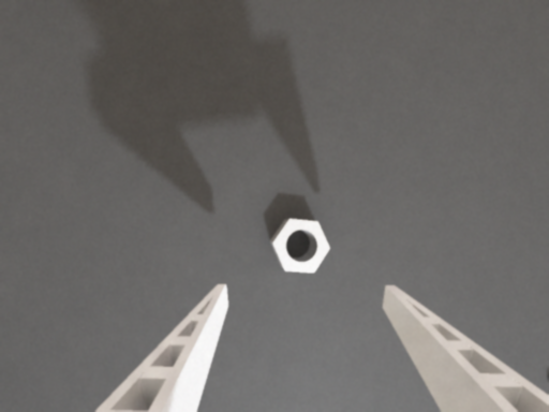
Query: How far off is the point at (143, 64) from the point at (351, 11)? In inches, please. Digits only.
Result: 6.6
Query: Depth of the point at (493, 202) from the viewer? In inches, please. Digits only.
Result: 6.7
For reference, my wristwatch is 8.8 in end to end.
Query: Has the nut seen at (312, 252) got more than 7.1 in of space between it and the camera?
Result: No
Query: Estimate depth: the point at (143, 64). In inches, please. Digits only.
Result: 5.6
